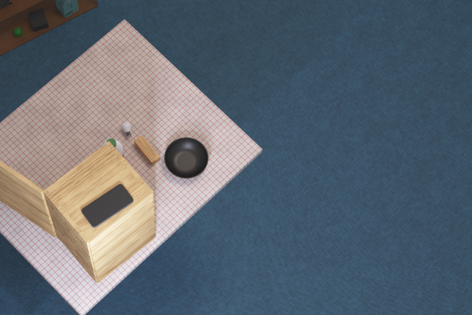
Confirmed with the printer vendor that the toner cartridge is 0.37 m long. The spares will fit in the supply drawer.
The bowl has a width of 0.15 m.
